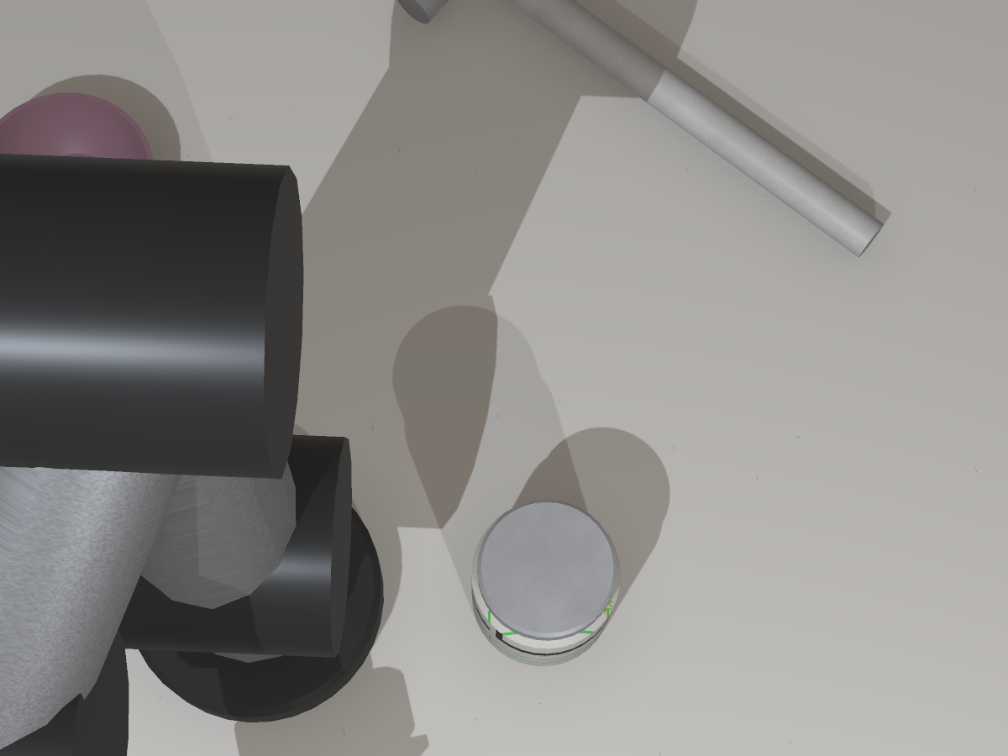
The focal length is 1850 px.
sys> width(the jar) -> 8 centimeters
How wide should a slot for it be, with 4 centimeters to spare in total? 12 centimeters
